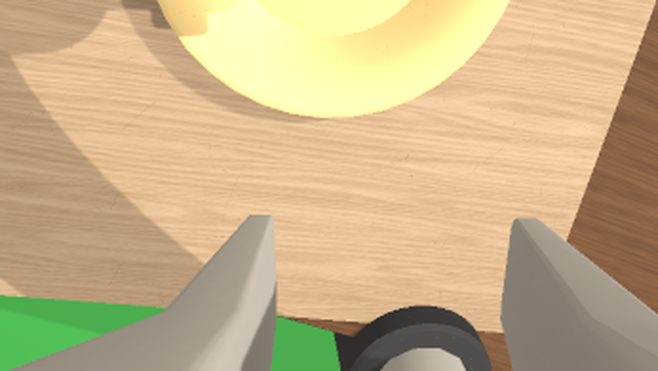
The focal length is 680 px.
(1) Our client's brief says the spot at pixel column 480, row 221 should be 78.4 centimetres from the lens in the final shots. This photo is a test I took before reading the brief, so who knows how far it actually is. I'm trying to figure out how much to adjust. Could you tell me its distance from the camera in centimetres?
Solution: ~38.8 centimetres.
